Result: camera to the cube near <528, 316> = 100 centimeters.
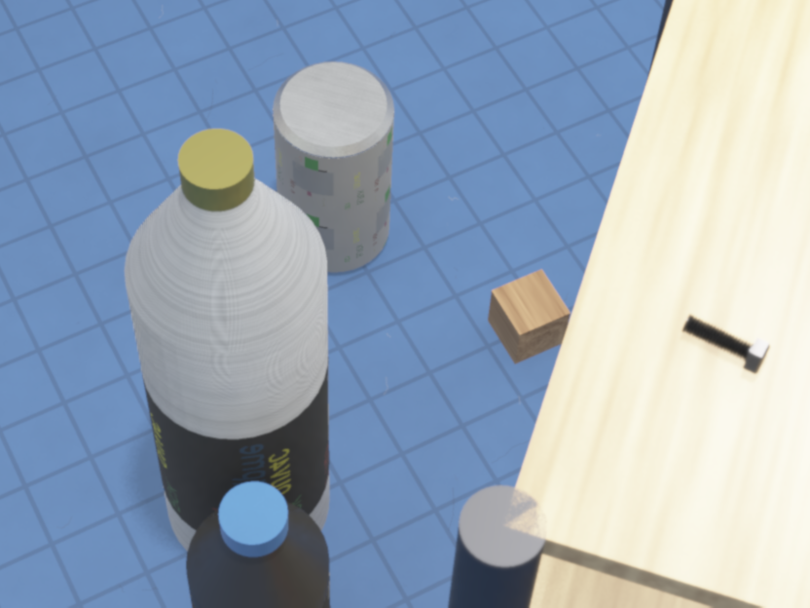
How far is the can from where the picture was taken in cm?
Approximately 95 centimeters

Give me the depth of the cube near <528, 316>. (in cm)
100 centimeters

